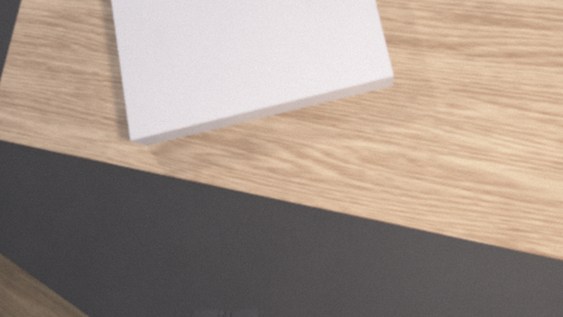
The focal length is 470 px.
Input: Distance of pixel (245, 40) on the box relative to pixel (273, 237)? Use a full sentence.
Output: As the crow flies, pixel (245, 40) on the box to pixel (273, 237) is 16.9 cm.
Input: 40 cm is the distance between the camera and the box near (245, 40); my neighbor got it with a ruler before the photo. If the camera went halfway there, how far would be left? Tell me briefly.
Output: That comes to 20 cm.
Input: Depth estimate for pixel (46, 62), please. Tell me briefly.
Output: In camera coordinates, pixel (46, 62) has a depth of 47.4 cm.
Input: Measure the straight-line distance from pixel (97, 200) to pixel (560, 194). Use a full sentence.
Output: Measured point to point, pixel (97, 200) and pixel (560, 194) are 39.4 cm apart.
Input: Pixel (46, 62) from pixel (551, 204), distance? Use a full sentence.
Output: Measured in 3D, the distance from pixel (46, 62) to pixel (551, 204) is 47.5 cm.
